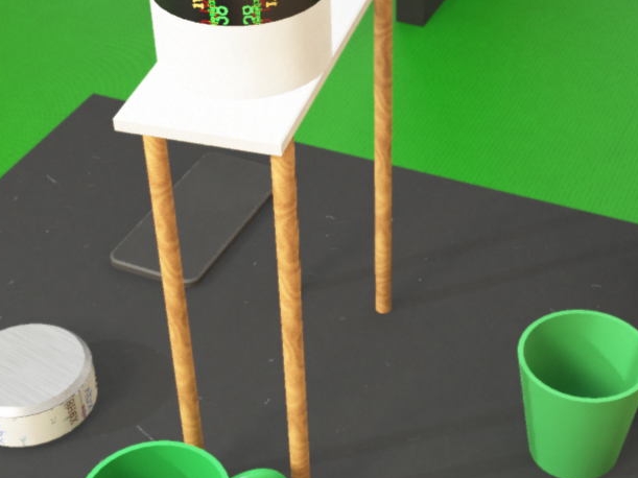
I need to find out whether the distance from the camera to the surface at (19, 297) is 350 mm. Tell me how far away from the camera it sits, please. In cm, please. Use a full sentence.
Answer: The distance between the lens and the surface at (19, 297) is 96.3 cm.
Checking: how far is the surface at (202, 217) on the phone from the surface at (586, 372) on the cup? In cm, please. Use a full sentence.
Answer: In the real scene, the surface at (202, 217) on the phone and the surface at (586, 372) on the cup are separated by 33.2 cm, point to point.
